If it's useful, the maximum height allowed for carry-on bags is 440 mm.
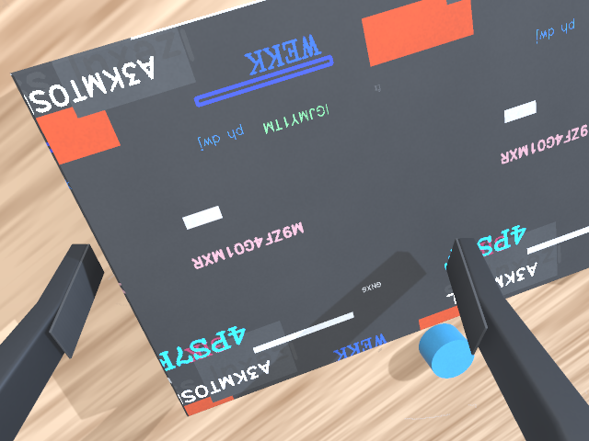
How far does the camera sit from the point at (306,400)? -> Its depth is about 203 mm.
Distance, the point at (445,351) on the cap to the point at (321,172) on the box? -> 112 mm
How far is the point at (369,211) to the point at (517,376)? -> About 56 mm.
